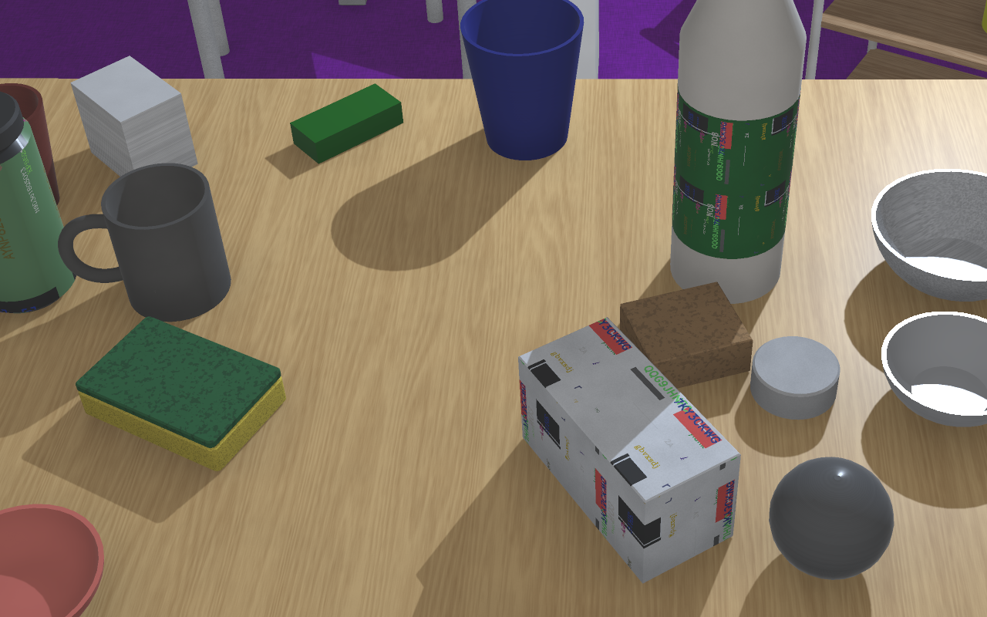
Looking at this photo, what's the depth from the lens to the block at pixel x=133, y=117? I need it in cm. Close to 104.7cm.
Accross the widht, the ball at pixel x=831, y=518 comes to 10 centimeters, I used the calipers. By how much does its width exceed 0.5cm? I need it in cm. Going by the figure you gave, it's 9.5cm.
